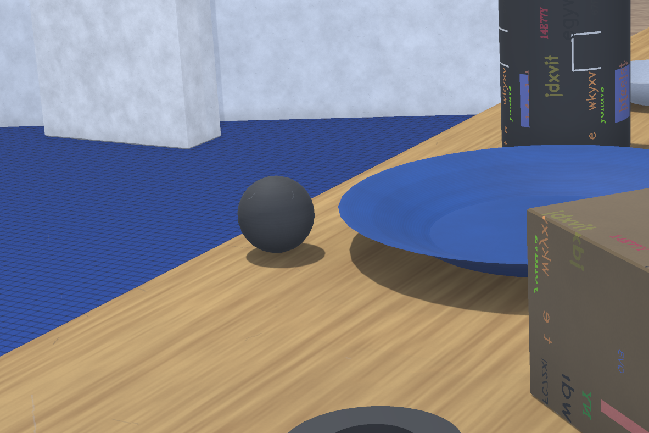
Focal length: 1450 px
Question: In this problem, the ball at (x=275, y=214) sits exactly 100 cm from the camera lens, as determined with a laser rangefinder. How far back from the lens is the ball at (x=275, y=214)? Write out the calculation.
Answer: Depth = 100.0 cm (from the question)
No estimate is needed, so the answer is 100.0 cm.
